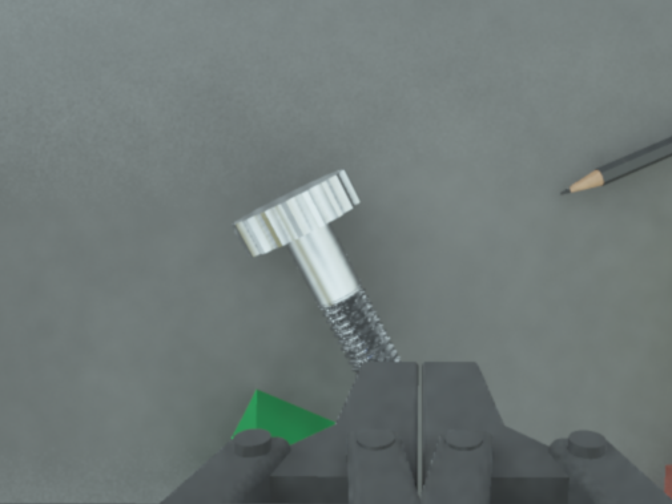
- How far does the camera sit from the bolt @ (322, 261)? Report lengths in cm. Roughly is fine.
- roughly 27cm
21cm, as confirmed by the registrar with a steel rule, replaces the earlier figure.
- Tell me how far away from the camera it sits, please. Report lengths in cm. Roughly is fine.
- 21cm
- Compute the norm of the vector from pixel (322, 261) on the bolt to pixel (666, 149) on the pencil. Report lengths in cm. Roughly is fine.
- roughly 13cm
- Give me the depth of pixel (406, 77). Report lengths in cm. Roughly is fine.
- roughly 23cm
